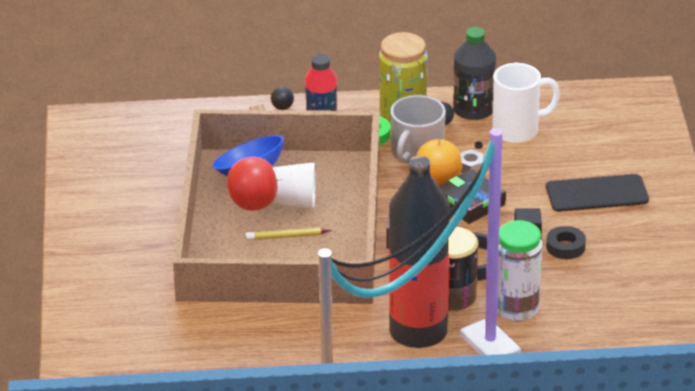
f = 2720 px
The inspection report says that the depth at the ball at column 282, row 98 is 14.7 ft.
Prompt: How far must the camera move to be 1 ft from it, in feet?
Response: 13.7 ft

